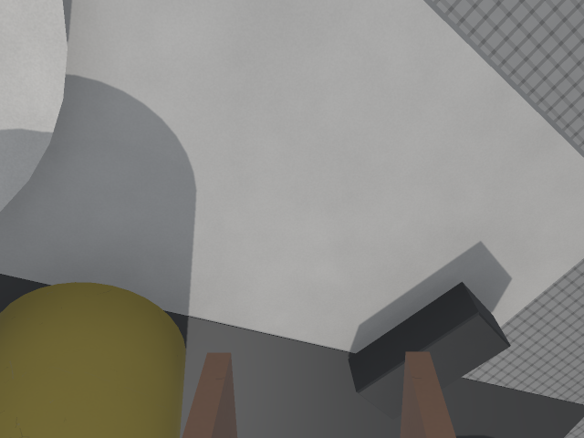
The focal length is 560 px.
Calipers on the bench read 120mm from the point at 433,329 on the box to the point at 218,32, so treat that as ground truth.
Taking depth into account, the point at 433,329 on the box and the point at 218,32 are 120mm apart.
